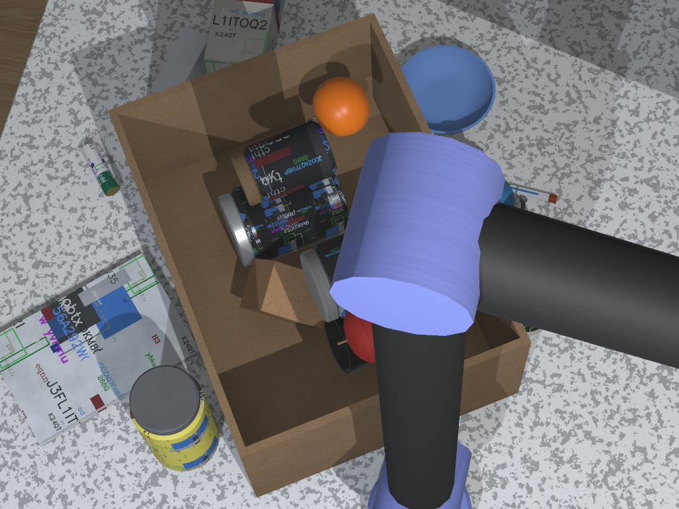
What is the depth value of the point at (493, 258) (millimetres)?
785 millimetres.
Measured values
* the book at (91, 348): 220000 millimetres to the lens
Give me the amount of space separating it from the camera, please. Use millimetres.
It looks closer to 1569 millimetres, so I'd double-check that 220000 millimetres.
